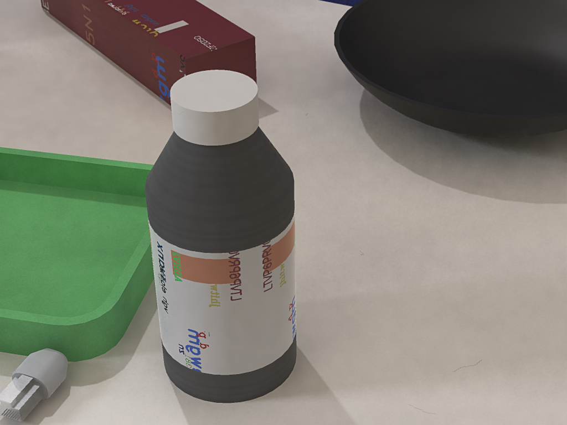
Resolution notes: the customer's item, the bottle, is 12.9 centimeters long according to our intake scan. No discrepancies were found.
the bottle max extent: 12.9 centimeters
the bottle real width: 5.2 centimeters
